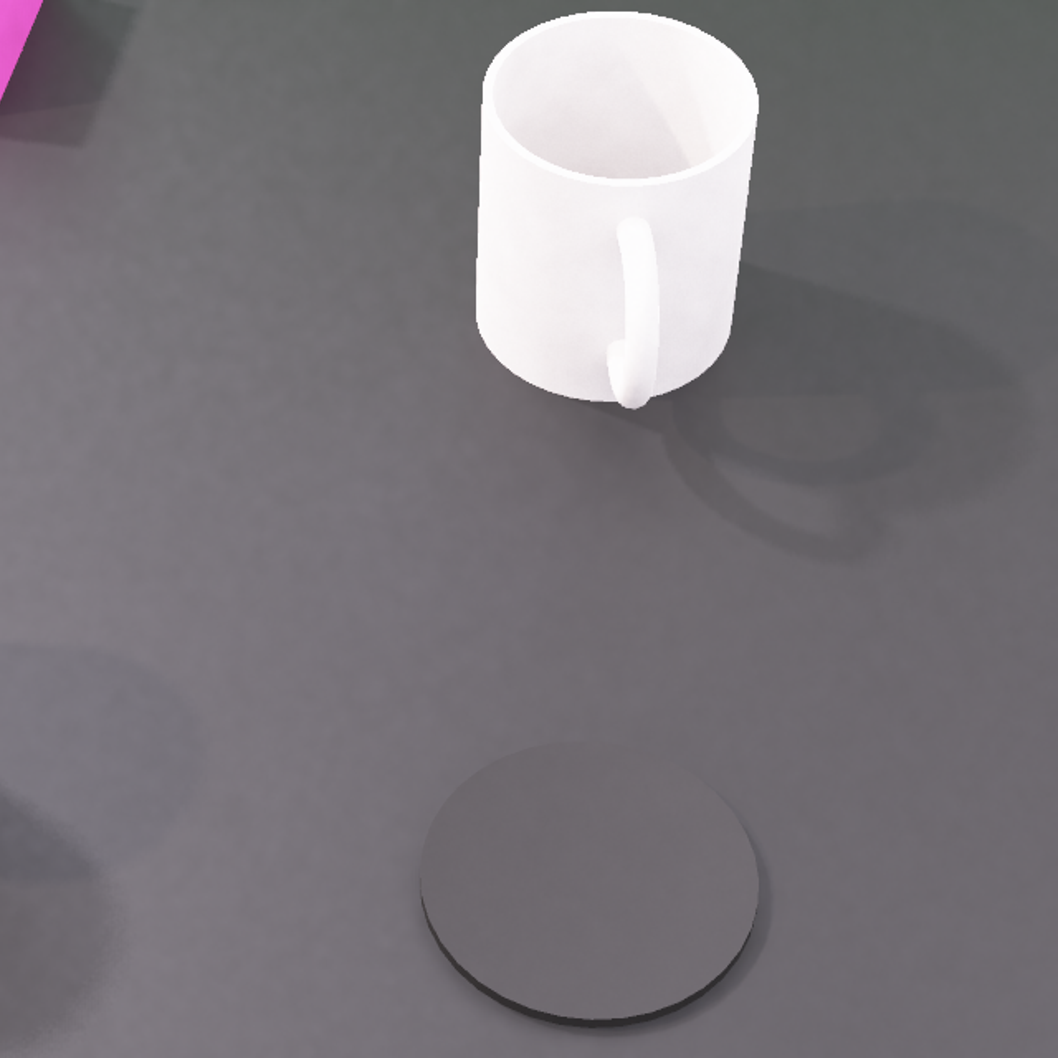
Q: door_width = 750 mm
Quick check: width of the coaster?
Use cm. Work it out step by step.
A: Distance from the camera ≈ 75.5 cm
Opposite edges: (420, 884), (757, 884)
Apparent span = 757 - 420 = 337 px
Focal length ≈ 2810 px
Actual span = distance from the camera × apparent span / focal length = 75.5 × 337 / 2810 = 9.1 cm
